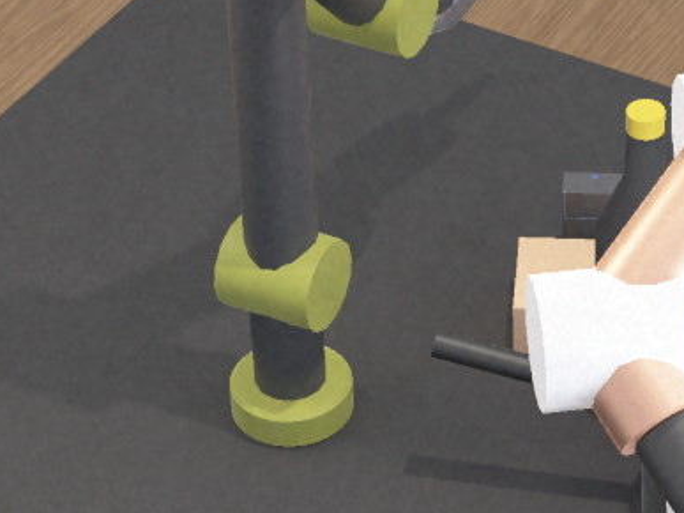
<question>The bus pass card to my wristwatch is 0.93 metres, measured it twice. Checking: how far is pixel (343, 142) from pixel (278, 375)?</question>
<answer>0.4 metres</answer>
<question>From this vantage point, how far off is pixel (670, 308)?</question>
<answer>2.05 metres</answer>
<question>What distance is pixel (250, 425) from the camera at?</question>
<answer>2.63 metres</answer>
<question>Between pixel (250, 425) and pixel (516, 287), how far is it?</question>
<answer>0.25 metres</answer>
